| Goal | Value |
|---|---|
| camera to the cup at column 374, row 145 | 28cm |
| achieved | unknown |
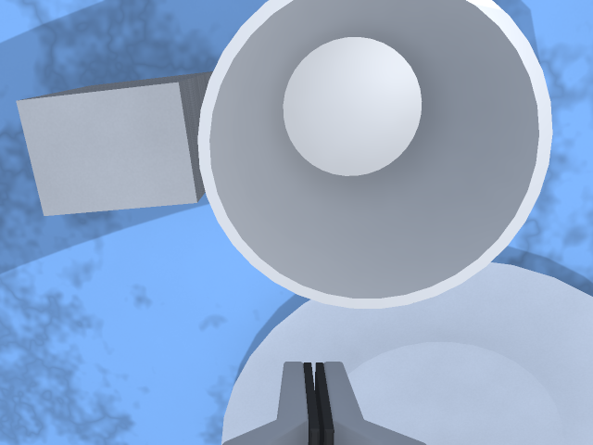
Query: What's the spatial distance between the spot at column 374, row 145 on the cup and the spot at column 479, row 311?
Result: Around 8.2cm
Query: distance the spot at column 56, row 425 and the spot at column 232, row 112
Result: Around 21.2cm
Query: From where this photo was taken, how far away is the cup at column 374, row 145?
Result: Around 22.8cm
